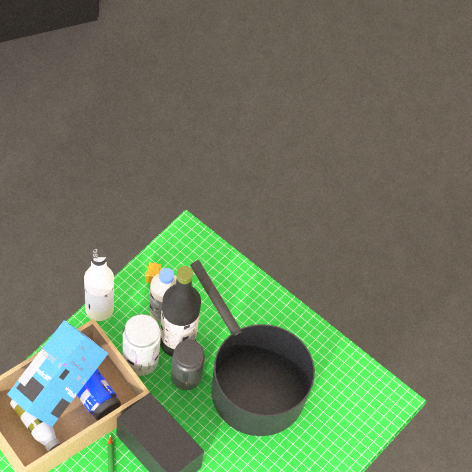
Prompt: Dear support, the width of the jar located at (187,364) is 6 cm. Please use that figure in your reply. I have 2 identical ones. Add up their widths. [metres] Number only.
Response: 0.12

